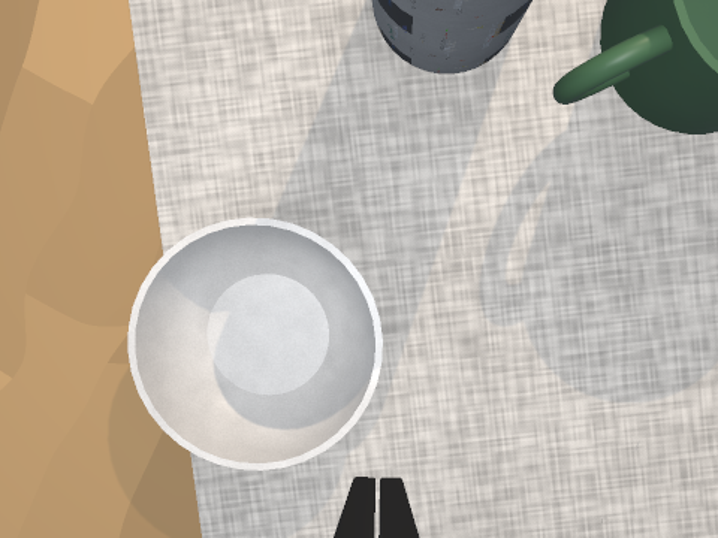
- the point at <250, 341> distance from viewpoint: 13 in.
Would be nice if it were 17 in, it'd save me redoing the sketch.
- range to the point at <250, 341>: 13 in.
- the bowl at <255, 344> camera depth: 13 in.
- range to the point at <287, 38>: 12 in.
